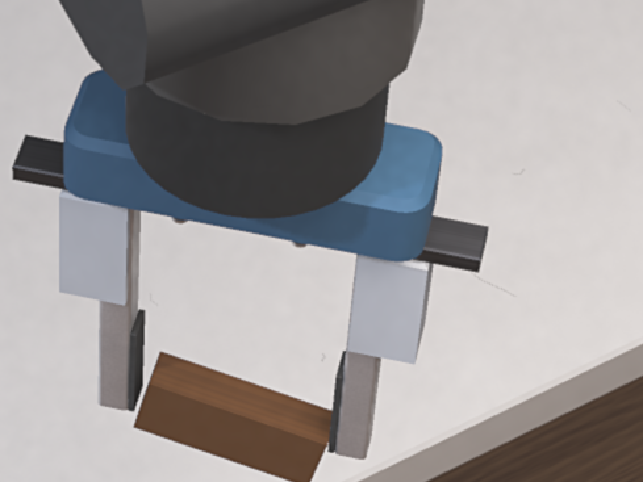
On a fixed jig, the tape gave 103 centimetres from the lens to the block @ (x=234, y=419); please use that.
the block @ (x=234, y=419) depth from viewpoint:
103 centimetres.
